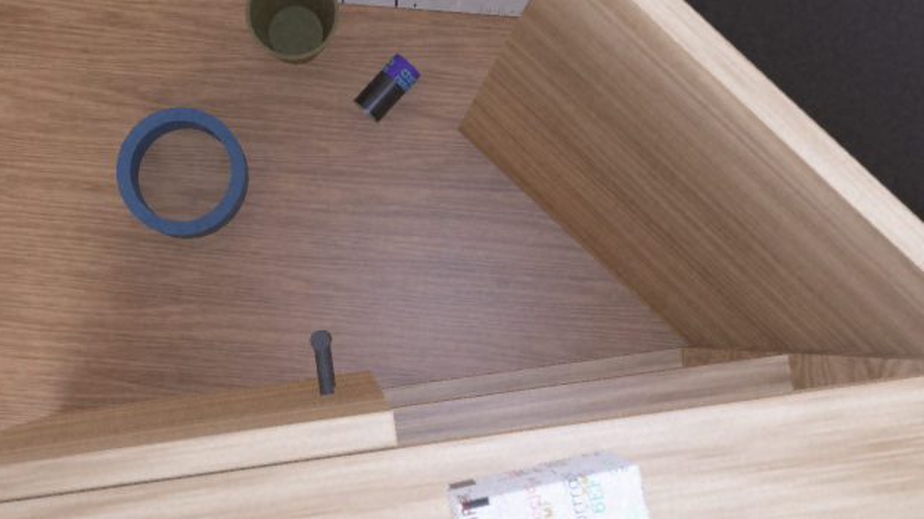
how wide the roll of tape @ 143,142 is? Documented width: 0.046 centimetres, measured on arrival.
0.046 centimetres can't be right. It looks like about 9.9 centimetres.

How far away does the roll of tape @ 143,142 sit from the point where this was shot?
116.9 centimetres.

